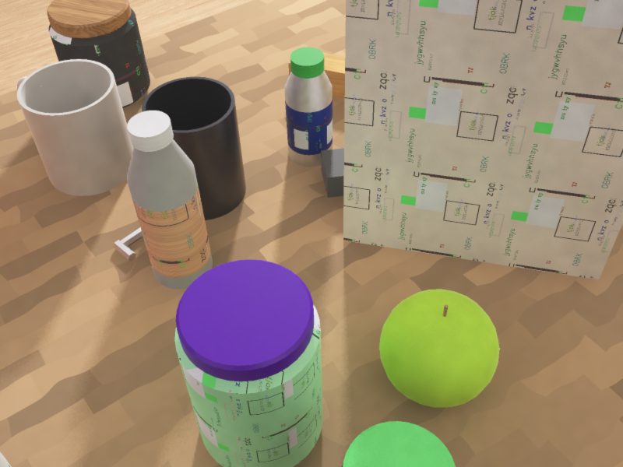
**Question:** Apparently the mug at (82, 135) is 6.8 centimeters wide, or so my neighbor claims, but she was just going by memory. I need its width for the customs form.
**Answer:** 8.1 centimeters

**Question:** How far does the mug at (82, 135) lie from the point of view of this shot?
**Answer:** 62.3 centimeters

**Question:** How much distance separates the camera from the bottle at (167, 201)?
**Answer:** 51.9 centimeters

